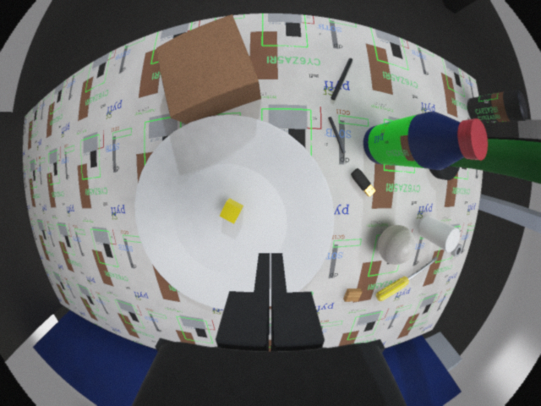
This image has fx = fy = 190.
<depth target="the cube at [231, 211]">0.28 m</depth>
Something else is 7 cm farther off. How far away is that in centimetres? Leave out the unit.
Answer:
35
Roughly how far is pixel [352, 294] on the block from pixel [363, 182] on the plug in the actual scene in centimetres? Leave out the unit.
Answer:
22.5
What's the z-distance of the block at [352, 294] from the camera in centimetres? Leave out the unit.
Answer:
33.6
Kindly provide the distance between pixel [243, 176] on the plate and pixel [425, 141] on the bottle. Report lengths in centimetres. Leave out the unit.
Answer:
25.2
